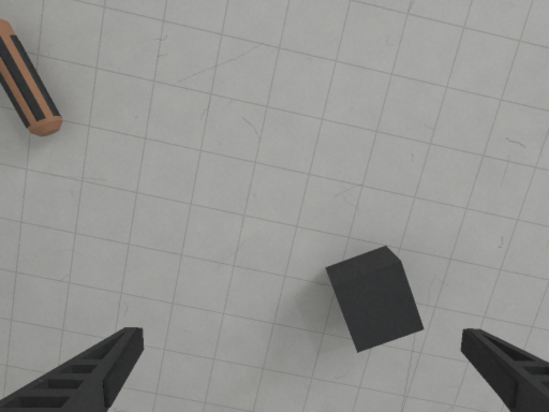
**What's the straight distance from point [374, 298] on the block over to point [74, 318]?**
154 mm.

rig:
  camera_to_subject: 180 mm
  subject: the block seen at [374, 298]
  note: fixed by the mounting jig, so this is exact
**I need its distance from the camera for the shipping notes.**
180 mm.

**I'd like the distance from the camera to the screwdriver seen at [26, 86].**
170 mm.

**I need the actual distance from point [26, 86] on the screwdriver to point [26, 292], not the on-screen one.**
103 mm.

